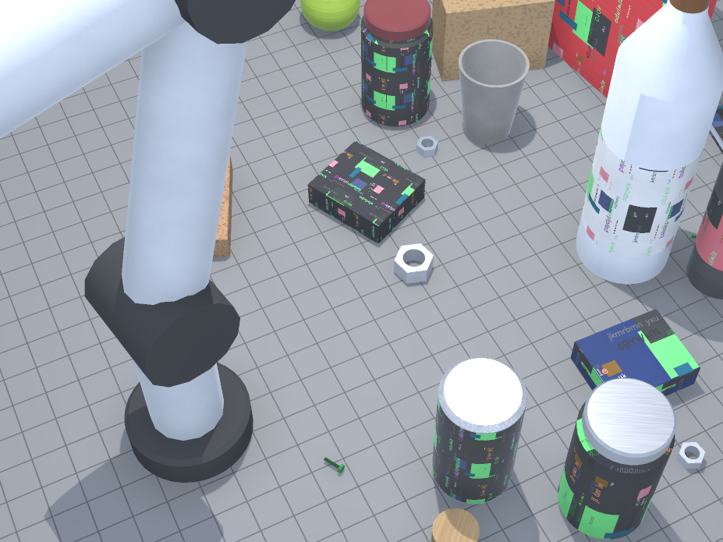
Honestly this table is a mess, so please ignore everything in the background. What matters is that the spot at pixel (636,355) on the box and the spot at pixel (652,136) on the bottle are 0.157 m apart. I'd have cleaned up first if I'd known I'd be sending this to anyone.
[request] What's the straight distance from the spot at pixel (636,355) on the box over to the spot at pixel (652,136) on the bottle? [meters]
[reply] 0.157
